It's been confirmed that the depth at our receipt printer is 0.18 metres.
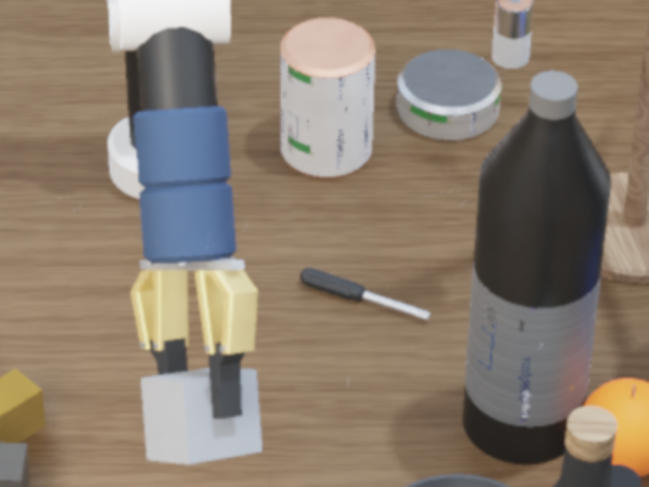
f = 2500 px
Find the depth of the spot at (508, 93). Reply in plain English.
Relative to the camera, the spot at (508, 93) sits at a depth of 2.1 metres.

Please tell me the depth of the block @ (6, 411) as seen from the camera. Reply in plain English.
The z-distance from the camera to the block @ (6, 411) is 1.76 metres.

